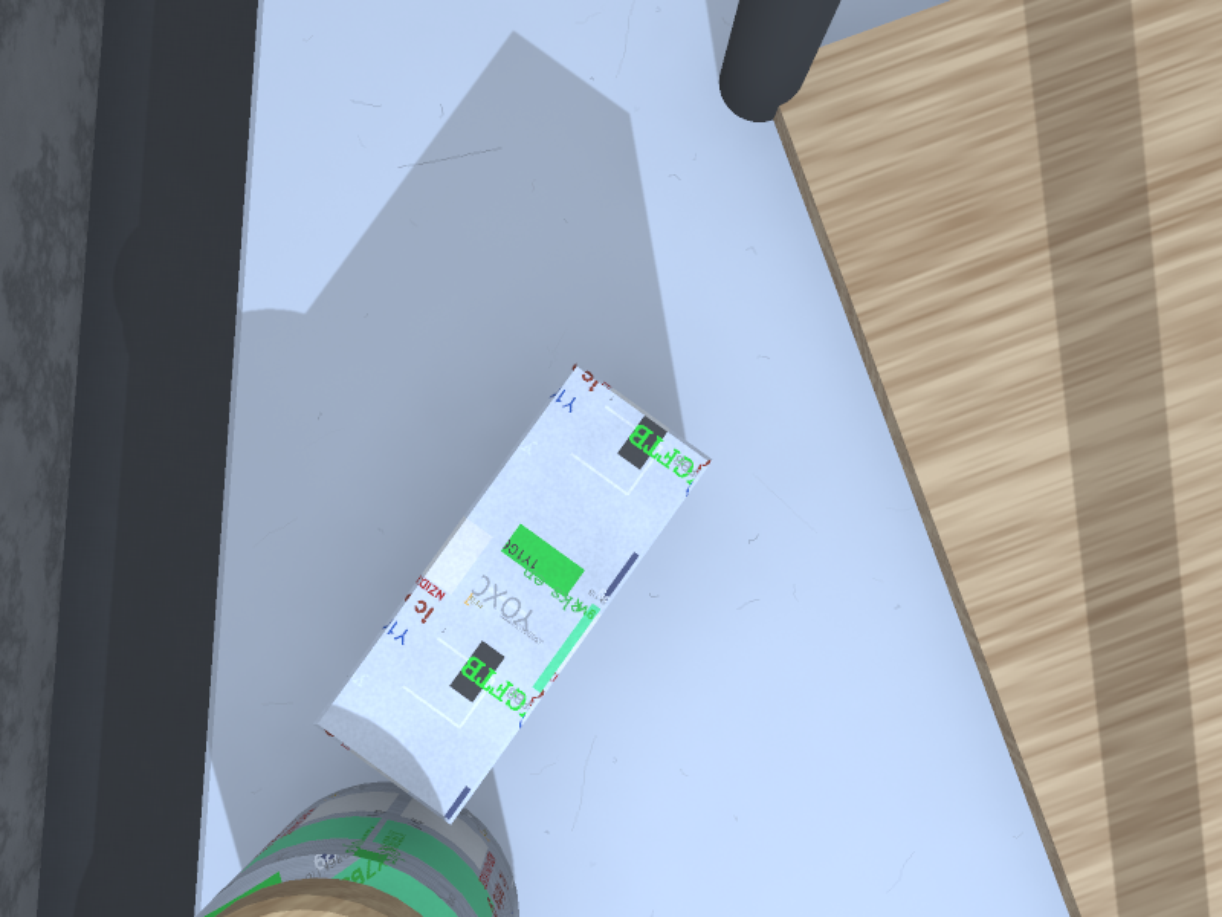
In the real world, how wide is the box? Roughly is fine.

Approximately 0.03 metres

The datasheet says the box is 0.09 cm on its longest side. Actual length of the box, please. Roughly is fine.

Roughly 0.09 metres. The 0.09 cm figure must have the wrong number or unit.

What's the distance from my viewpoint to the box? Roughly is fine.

Approximately 0.26 metres

